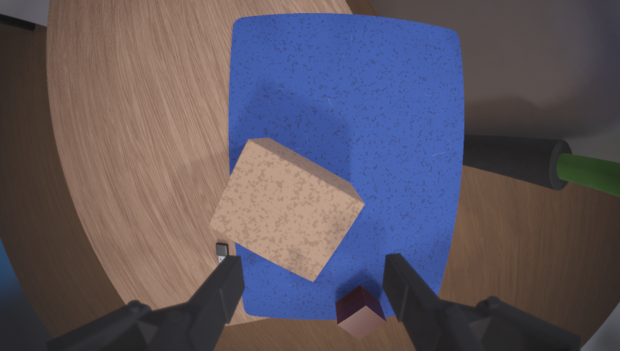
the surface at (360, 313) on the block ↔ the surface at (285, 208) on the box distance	0.184 metres
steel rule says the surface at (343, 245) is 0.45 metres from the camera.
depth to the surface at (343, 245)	0.45 metres
